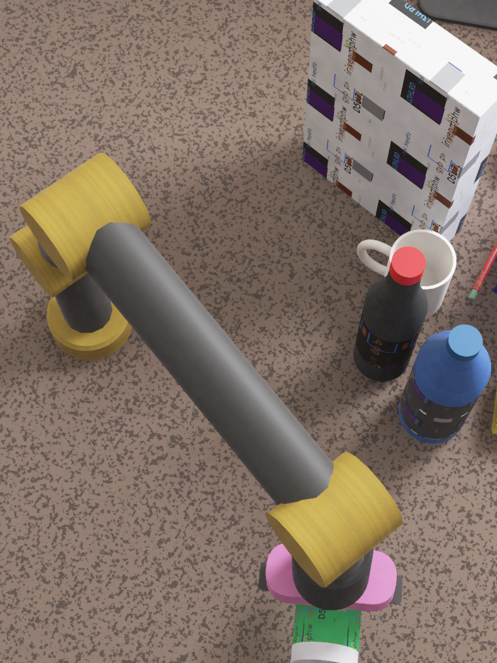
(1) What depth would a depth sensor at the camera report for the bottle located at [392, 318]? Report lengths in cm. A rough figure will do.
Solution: 102 centimetres from the camera.
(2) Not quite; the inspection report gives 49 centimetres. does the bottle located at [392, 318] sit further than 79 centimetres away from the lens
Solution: no
